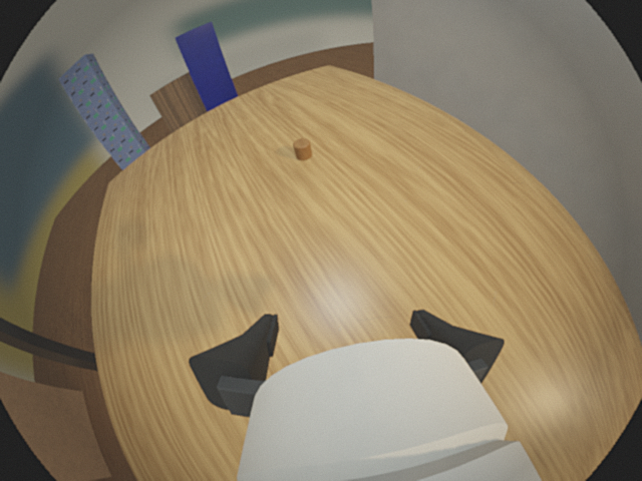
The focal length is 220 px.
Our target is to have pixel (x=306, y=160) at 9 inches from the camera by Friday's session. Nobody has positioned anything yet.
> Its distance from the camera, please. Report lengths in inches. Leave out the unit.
11.8
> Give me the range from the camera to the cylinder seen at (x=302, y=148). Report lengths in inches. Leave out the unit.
11
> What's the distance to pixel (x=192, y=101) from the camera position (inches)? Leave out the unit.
60.8
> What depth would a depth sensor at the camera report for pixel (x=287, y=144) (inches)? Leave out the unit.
12.9
